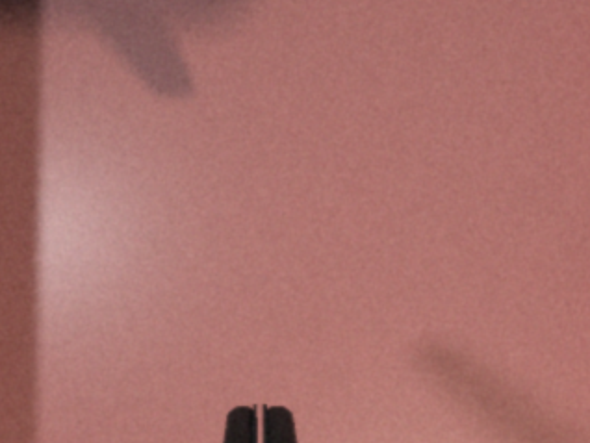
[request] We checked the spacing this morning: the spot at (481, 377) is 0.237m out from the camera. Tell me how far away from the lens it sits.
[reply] 0.237m
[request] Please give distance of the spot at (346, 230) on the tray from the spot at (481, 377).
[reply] 0.077m
